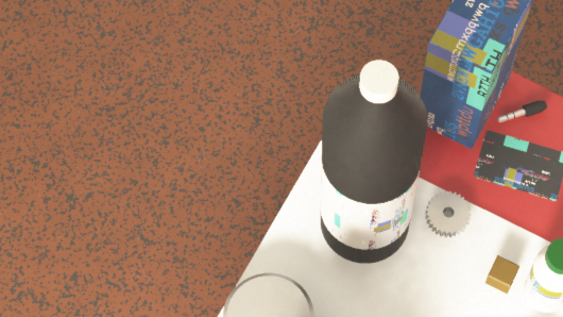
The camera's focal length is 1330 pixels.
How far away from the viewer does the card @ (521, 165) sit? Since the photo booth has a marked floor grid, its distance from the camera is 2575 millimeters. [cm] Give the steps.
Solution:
Distance = 257.5 cm, as given
There's nothing to calculate: the depth is 257.5 cm.
